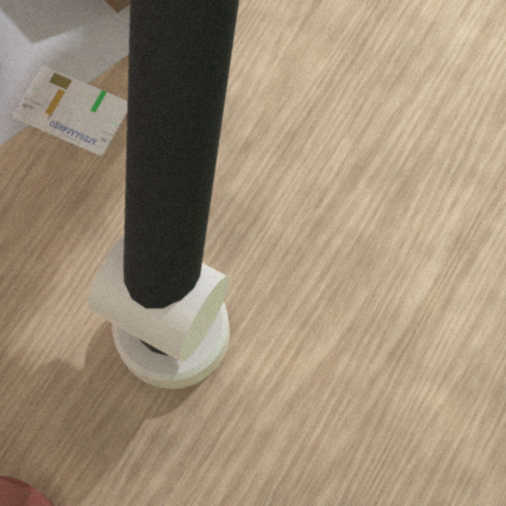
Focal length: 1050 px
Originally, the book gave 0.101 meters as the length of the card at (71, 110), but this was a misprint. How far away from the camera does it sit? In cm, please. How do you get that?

Actual size ≈ 8.4 cm
Edge pixels: (27, 90), (116, 129)
Size in the image = √((116 - 27)² + (129 - 90)²) = 97 px
Distance = focal length × actual size / size in the image = 1050 × 8.4 / 97 = 90.9 cm
